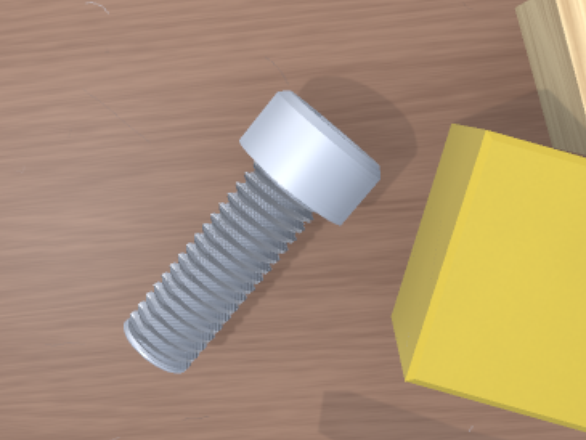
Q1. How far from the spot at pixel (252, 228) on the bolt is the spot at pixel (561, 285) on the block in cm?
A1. 6.8

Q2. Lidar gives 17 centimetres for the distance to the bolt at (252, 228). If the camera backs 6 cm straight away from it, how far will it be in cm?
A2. 23

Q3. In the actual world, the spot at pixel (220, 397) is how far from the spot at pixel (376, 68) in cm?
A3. 9

